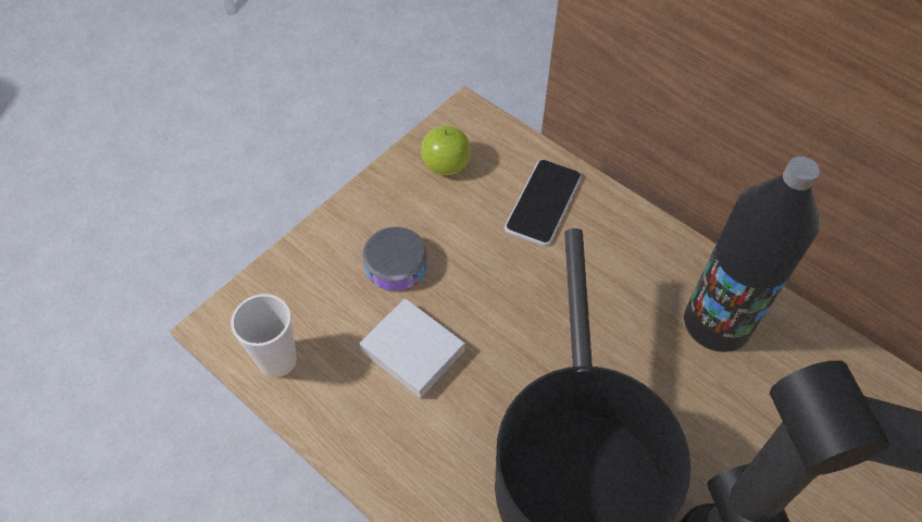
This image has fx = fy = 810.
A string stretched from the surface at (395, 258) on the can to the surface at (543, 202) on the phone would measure 232 millimetres.
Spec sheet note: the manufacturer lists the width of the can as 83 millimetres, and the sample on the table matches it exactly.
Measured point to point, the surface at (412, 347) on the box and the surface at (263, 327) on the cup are 185 millimetres apart.
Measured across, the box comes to 105 millimetres.
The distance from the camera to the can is 1071 millimetres.
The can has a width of 83 millimetres.
